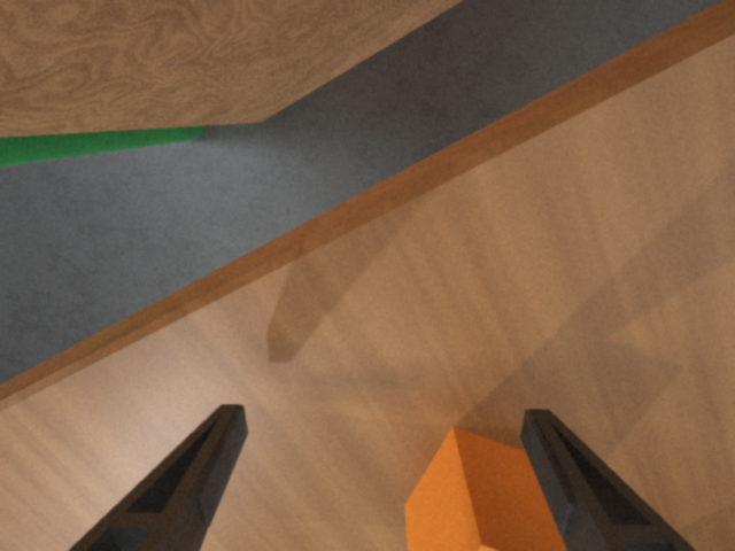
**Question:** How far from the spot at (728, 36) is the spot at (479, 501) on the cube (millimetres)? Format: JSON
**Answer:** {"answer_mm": 95}

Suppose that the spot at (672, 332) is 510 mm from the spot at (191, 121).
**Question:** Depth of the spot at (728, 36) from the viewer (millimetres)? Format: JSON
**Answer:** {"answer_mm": 68}

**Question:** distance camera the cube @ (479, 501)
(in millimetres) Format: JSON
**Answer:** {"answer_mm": 81}

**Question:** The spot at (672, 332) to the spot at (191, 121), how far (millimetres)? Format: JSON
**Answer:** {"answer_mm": 510}

